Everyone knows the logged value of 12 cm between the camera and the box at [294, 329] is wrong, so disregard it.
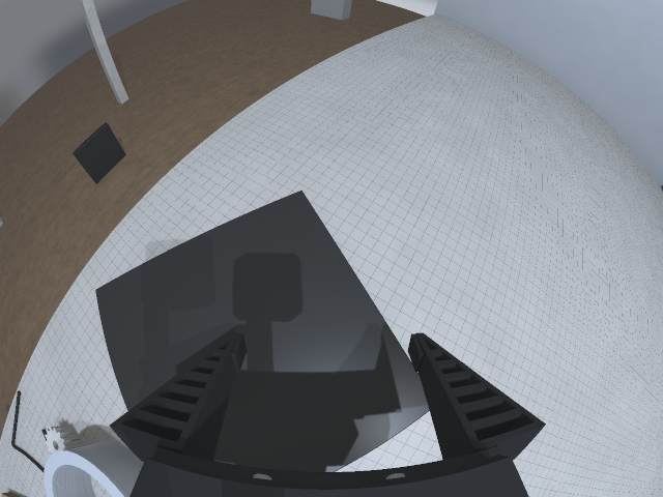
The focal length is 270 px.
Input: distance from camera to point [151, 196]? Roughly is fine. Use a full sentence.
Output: In camera coordinates, point [151, 196] has a depth of 21 cm.
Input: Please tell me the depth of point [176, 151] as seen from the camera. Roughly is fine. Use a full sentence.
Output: Along the camera's viewing axis, point [176, 151] is 110 cm out.
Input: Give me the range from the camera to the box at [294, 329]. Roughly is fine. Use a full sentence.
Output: Seen from the camera, the box at [294, 329] lies at a depth of 16 cm.
